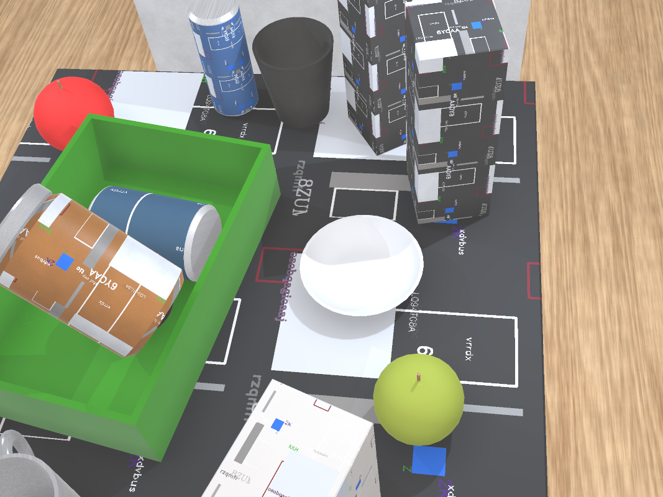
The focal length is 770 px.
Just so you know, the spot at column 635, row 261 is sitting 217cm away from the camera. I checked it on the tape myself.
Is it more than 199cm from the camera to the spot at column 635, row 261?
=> Yep.
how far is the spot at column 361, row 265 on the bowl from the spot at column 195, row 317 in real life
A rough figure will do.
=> Roughly 23cm.
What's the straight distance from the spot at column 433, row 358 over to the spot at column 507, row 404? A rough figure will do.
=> Roughly 11cm.
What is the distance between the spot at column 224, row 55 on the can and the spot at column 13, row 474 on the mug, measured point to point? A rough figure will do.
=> Roughly 60cm.
